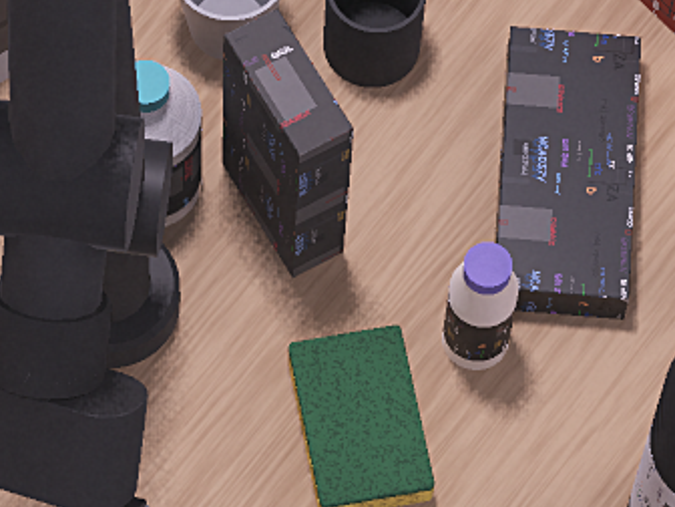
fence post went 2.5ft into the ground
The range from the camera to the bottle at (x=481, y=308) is 7.7ft.
